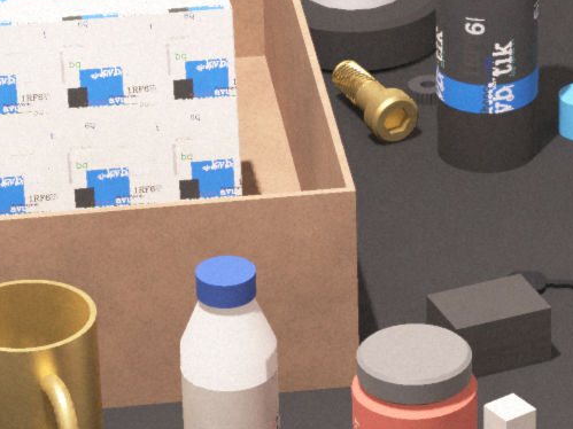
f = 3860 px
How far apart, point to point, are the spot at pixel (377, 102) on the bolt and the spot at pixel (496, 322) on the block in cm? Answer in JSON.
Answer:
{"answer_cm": 28}
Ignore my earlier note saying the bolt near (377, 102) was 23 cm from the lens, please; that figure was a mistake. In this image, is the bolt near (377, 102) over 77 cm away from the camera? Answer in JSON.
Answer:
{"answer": true}
